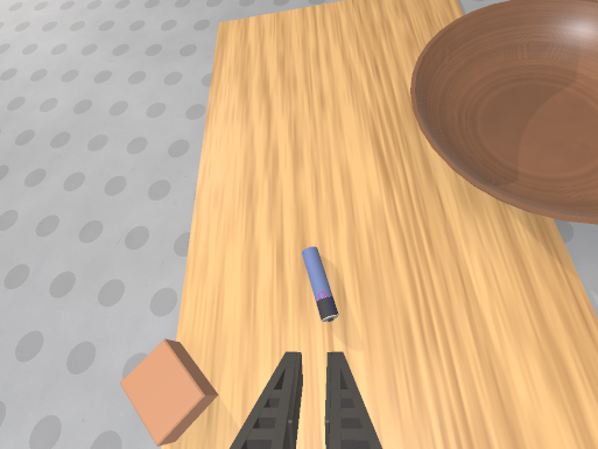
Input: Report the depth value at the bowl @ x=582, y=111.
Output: About 21.8 cm.
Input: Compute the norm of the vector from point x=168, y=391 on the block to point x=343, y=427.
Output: About 11.4 cm.
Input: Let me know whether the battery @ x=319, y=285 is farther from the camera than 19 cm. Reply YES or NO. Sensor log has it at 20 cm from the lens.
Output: YES.
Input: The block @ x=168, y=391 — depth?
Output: About 18.8 cm.
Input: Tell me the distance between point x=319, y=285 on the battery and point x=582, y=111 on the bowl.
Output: About 21.4 cm.
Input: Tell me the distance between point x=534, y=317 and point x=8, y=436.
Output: About 29.6 cm.
